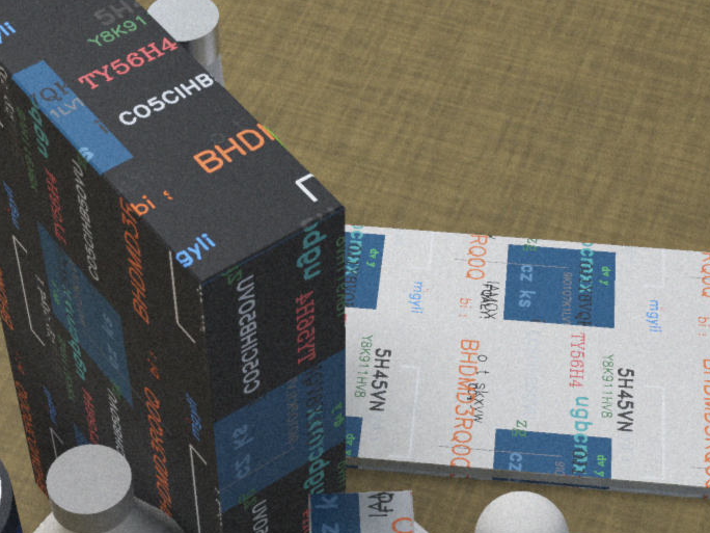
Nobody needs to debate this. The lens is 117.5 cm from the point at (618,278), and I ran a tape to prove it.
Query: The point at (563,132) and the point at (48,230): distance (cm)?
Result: roughly 51.6 cm
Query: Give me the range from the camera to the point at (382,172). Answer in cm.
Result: roughly 125 cm
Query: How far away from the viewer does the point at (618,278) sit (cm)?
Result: 117.5 cm
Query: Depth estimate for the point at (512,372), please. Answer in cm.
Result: roughly 112.7 cm
